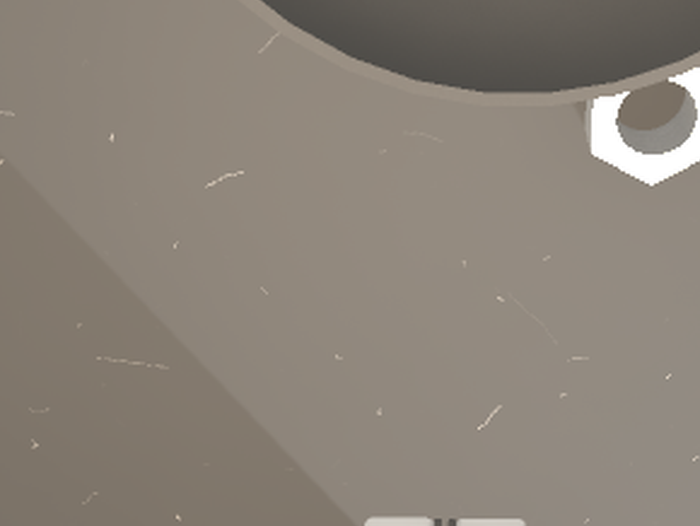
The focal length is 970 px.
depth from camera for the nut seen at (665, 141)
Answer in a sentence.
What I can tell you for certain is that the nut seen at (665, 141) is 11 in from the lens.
It's 11 in away.
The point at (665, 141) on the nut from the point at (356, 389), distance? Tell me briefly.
Straight line: 5.6 in.
